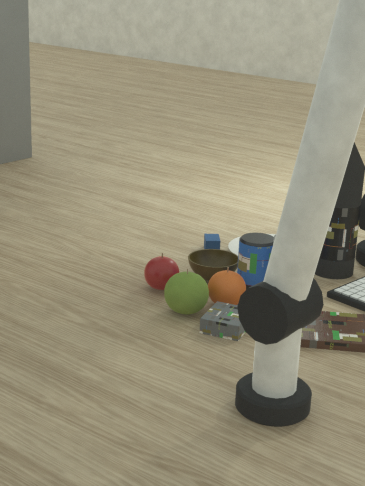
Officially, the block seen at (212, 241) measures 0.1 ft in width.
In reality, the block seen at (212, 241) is 0.1 ft wide.
